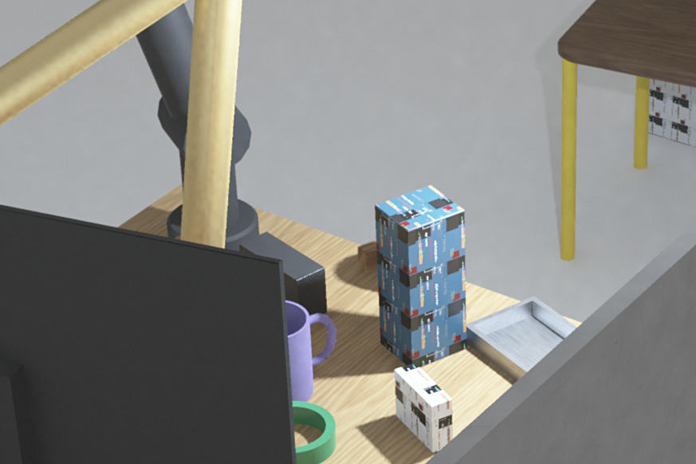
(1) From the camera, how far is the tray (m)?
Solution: Somewhere near 2.86 meters.
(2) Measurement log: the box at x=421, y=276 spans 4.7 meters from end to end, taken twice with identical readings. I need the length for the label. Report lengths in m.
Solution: That 4.7 meters doesn't fit this picture. I'd estimate 0.21 meters.
